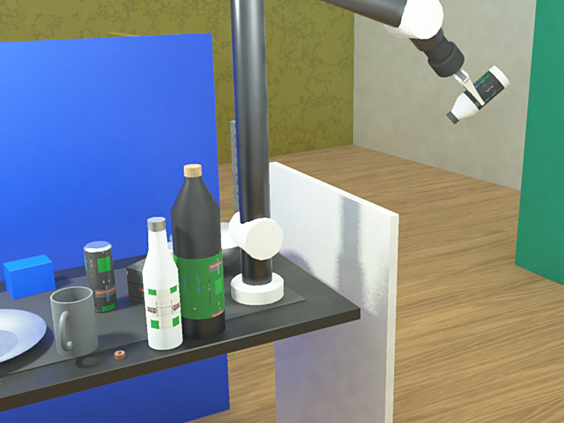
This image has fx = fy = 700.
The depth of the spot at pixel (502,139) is 467.2cm.
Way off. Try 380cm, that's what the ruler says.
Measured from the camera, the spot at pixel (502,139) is 380cm away.
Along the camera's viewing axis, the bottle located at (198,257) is 99.4cm out.
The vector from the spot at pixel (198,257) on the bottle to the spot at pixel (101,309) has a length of 23.1cm.
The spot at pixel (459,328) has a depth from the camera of 222.7cm.
